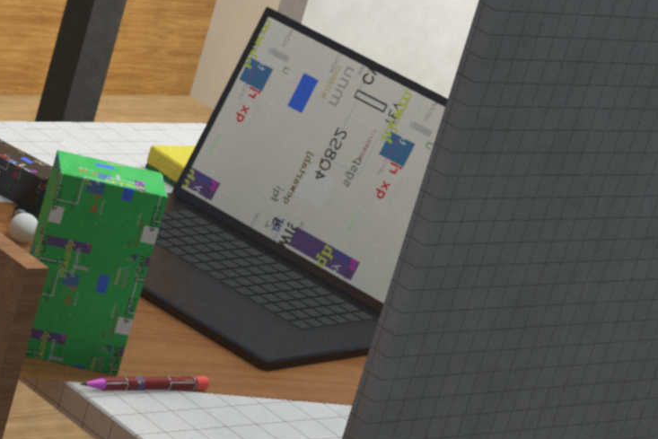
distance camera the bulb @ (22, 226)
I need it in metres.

Approximately 2.79 m

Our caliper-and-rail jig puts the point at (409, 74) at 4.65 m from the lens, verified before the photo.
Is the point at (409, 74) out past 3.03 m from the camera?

Yes

